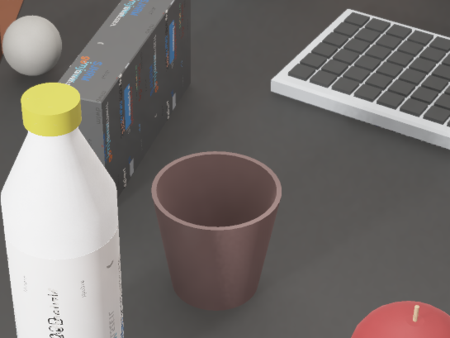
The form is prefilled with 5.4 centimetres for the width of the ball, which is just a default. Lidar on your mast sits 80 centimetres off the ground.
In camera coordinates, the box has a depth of 88.3 centimetres.
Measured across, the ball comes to 4.6 centimetres.
